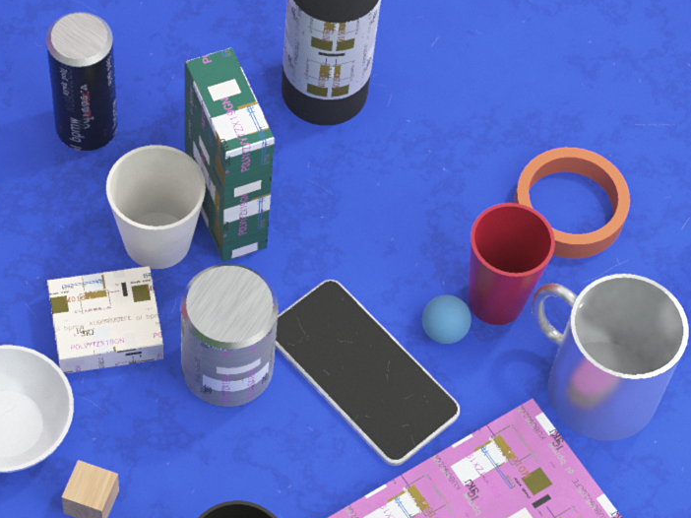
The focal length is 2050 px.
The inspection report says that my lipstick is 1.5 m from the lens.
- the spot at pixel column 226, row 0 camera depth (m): 1.8
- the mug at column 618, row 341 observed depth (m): 1.7
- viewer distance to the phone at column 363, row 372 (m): 1.6
